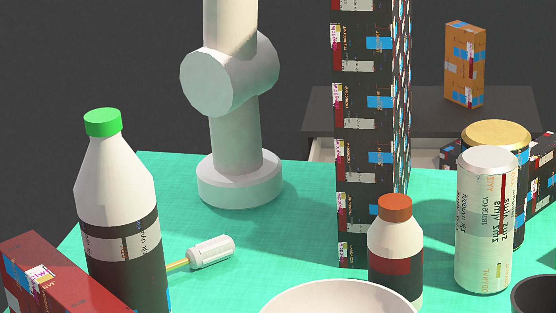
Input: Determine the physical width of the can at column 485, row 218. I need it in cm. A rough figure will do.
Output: ~5 cm.
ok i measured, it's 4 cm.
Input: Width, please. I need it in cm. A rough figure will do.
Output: 4 cm.
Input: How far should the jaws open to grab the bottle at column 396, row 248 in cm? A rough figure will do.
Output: ~4 cm.
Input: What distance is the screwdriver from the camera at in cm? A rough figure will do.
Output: ~71 cm.
